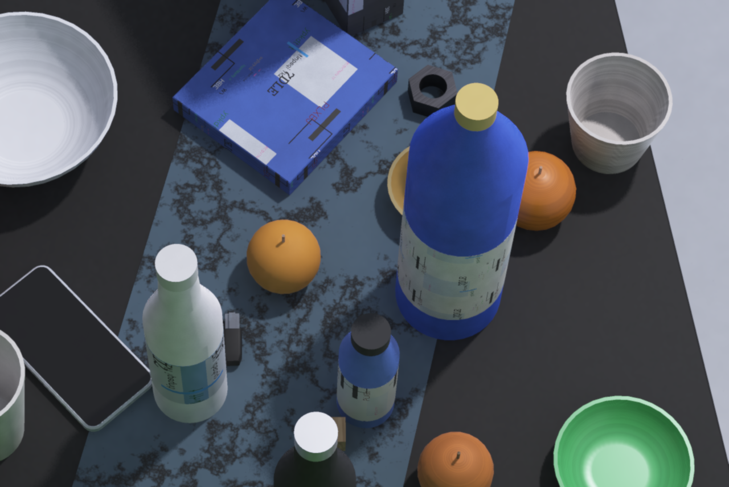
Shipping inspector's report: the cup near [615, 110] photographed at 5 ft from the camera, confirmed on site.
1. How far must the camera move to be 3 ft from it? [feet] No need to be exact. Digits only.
2
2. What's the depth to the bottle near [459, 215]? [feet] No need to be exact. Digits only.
4
